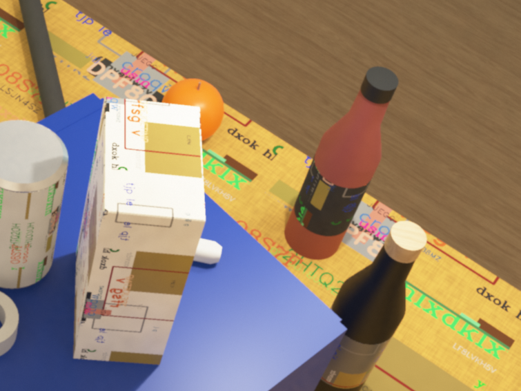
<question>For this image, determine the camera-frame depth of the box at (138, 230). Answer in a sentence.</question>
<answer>Along the camera's viewing axis, the box at (138, 230) is 744 millimeters out.</answer>
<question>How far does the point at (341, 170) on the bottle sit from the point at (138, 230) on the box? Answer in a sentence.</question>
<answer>Between the point at (138, 230) on the box and the point at (341, 170) on the bottle, the distance is 413 millimeters.</answer>
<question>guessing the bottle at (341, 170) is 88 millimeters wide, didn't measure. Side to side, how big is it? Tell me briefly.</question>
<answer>The bottle at (341, 170) has a width of 58 millimeters.</answer>
